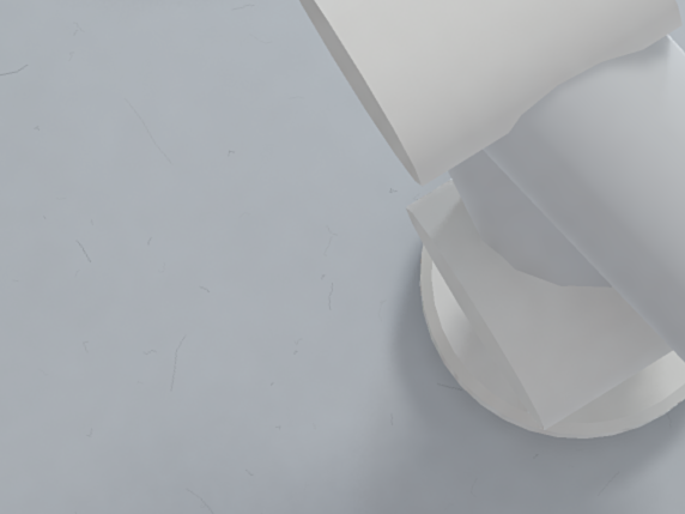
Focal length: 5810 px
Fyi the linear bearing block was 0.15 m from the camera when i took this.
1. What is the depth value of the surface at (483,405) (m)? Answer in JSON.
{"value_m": 2.13}
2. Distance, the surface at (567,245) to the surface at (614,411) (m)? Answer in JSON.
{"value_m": 0.2}
